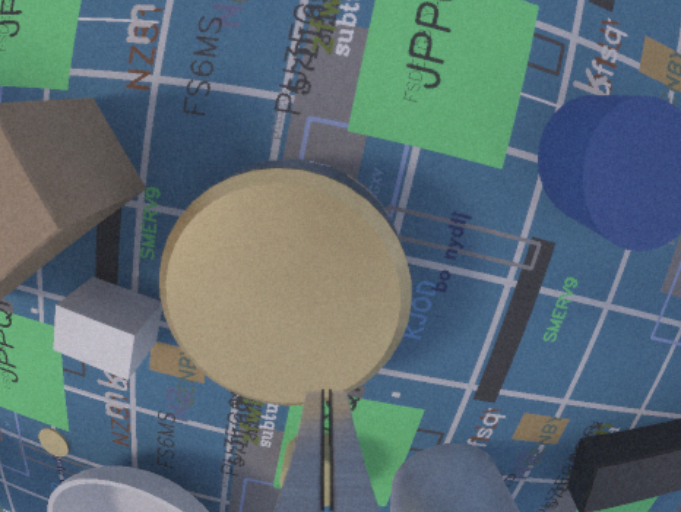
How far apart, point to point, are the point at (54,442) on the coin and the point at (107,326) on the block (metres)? That's roughly 0.118 metres.
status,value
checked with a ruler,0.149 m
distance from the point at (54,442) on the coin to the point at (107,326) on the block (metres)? It comes to 0.149 metres.
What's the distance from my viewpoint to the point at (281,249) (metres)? 0.185 metres from the camera.
